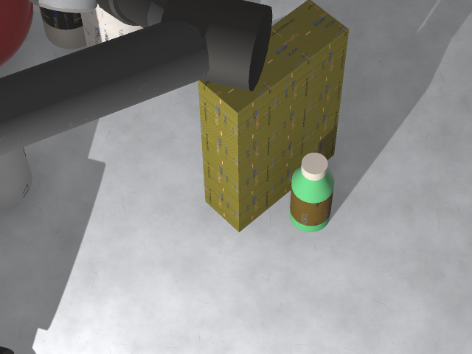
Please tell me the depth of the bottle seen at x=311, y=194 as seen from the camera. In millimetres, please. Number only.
1245
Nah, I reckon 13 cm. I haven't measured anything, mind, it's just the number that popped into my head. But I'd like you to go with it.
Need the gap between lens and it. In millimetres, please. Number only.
1245
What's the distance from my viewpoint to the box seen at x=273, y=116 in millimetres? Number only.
1176
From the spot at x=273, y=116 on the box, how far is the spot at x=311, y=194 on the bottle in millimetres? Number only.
119
